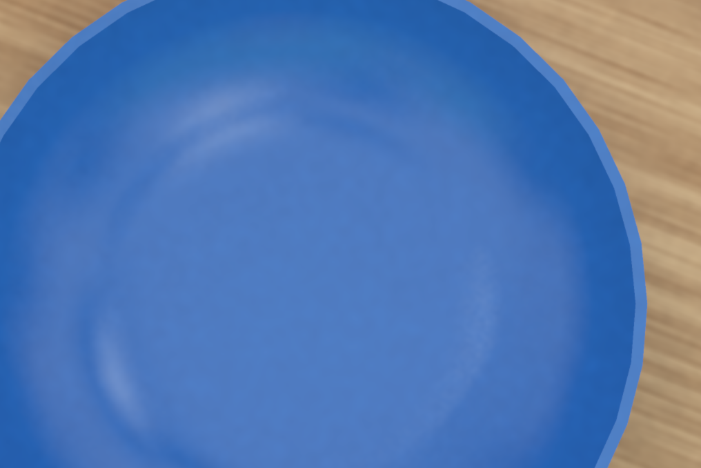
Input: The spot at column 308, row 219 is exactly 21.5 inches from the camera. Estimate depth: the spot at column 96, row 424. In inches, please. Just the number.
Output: 21.1
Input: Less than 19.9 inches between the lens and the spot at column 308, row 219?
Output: nope
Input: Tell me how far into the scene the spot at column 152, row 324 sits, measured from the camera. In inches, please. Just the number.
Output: 21.4
